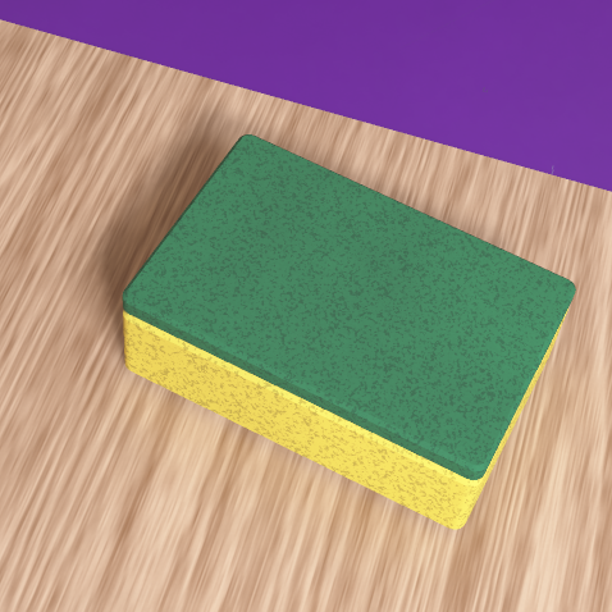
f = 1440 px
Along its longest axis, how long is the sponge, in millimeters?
I'd say 92 millimetres.
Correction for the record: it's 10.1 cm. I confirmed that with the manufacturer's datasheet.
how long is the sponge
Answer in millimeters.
According to the information above, 101 millimetres.
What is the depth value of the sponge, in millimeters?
It's 361 millimetres away.
